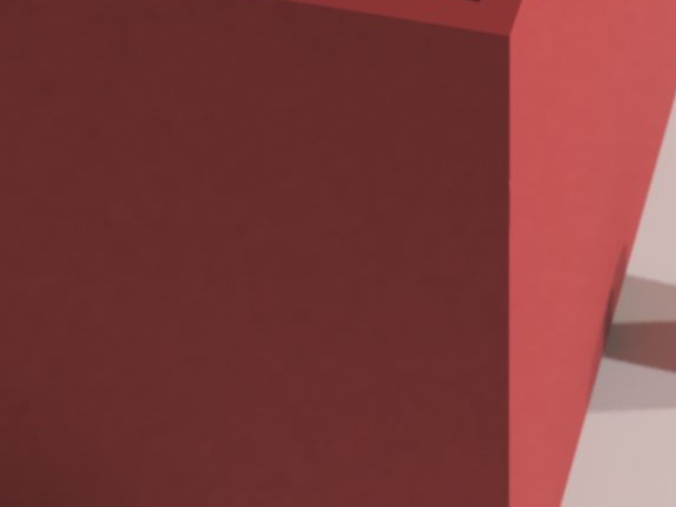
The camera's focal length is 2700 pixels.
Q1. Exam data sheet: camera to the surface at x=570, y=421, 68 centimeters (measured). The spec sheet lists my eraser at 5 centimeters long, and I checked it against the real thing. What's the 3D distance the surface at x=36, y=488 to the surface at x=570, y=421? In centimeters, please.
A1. I get 14 centimeters.

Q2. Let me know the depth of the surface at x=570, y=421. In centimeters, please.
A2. You said it's 68 centimeters.

